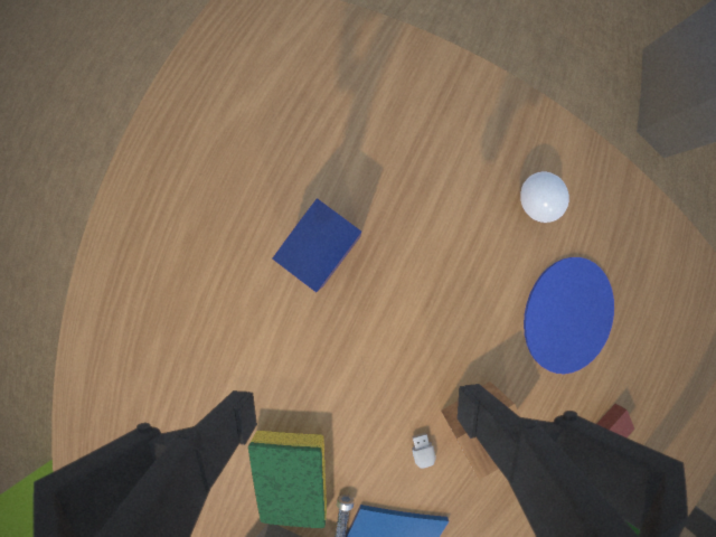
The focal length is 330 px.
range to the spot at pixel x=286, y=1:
9.4 inches
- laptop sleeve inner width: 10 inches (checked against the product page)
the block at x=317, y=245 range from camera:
7.8 inches
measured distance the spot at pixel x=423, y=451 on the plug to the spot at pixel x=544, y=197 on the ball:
8.7 inches
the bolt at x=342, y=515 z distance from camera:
9.5 inches
